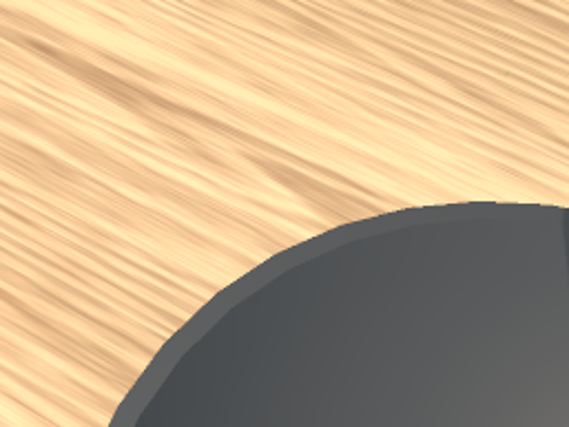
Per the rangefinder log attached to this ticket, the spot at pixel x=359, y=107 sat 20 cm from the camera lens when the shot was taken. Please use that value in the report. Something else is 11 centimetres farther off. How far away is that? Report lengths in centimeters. 31 centimetres
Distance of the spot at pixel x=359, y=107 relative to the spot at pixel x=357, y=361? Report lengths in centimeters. 6.8 centimetres
